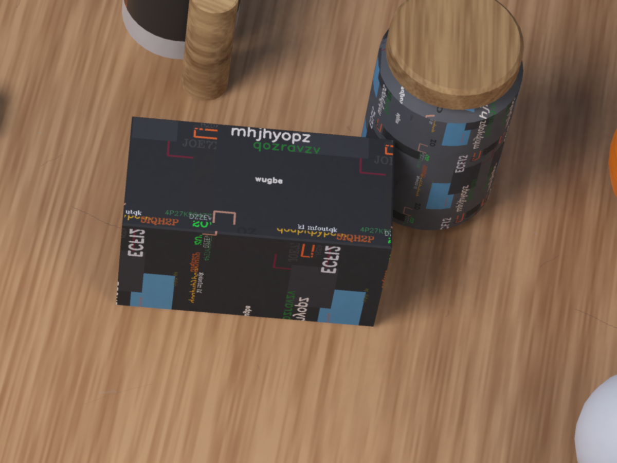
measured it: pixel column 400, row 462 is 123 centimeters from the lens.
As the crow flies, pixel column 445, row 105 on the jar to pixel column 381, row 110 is 4 centimeters.
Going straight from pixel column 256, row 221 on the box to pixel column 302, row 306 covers 6 centimeters.
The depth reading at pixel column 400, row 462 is 123 centimeters.
